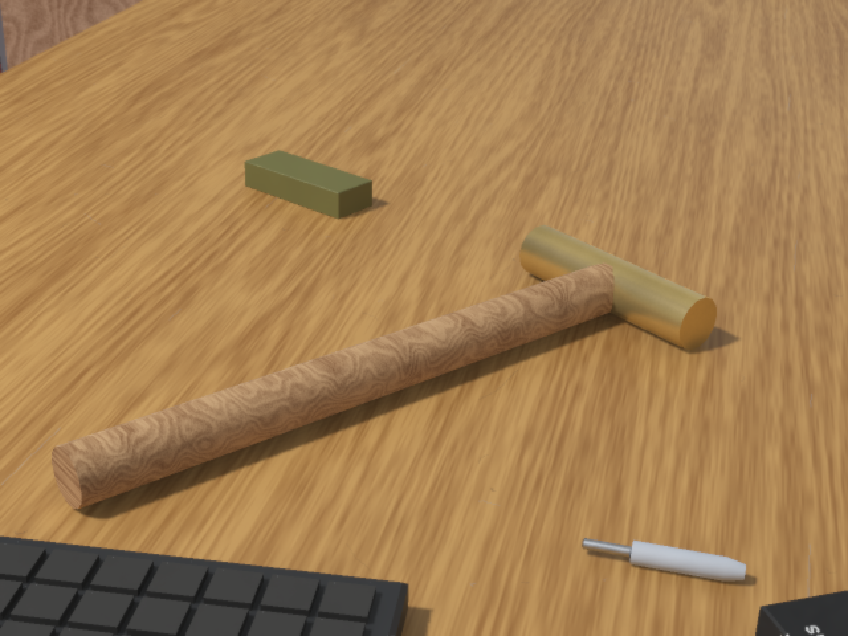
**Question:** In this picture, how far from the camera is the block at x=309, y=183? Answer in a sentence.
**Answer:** The block at x=309, y=183 is at a depth of 772 millimetres.

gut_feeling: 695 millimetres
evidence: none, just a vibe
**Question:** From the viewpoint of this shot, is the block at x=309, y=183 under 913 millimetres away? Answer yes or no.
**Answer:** Yes

